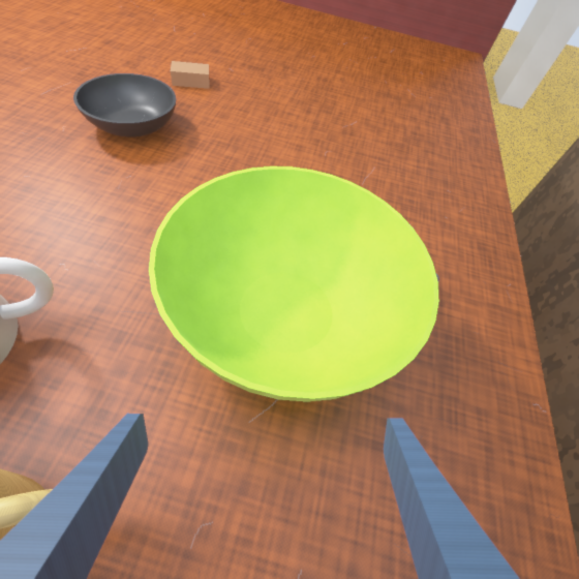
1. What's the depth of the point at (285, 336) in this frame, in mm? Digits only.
275
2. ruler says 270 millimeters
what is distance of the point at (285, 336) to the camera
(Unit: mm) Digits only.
270
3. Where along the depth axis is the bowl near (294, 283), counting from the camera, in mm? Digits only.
300
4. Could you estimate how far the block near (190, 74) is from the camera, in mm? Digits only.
455
